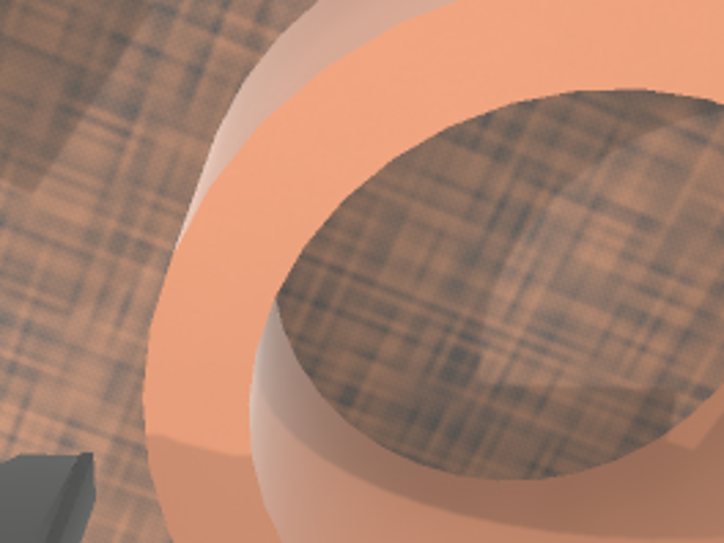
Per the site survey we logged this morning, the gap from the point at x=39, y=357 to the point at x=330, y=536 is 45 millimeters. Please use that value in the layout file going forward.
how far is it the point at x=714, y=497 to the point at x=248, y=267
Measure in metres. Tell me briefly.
0.065 meters
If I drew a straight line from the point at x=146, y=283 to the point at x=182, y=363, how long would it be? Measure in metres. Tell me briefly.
Straight line: 0.04 meters.
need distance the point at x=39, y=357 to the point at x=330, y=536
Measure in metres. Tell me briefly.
0.045 meters
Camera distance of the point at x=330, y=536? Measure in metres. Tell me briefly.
The depth is 0.12 meters.
